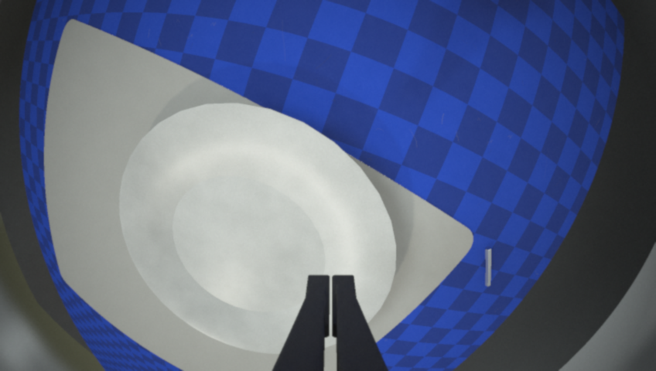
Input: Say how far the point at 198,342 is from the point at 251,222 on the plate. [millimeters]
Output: about 186 millimetres
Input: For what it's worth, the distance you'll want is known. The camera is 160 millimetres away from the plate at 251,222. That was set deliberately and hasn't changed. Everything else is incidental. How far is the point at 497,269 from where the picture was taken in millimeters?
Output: about 176 millimetres
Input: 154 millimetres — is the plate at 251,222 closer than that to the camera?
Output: no
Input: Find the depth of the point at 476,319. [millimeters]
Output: about 199 millimetres
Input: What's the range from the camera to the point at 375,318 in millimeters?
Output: about 194 millimetres
